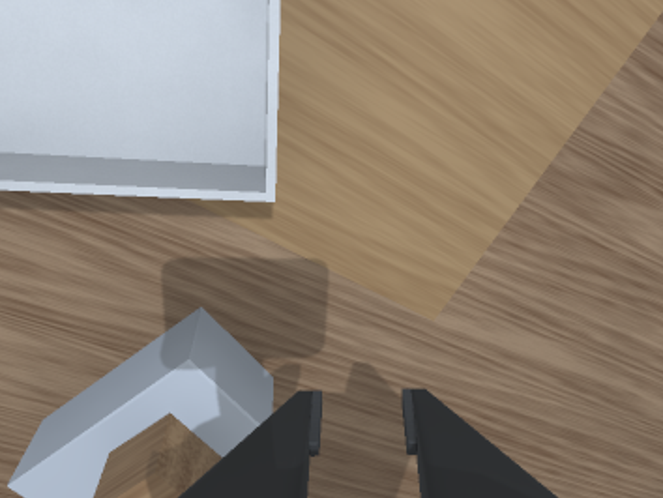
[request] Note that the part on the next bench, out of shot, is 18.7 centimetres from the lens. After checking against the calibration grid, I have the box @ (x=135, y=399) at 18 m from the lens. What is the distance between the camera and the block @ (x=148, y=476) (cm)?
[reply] ~15.9 centimetres
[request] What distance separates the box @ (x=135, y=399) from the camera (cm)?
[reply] 18 m can't be right. It looks like about 17.9 centimetres.
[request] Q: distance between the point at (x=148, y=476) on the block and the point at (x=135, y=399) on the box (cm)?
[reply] ~2.8 centimetres
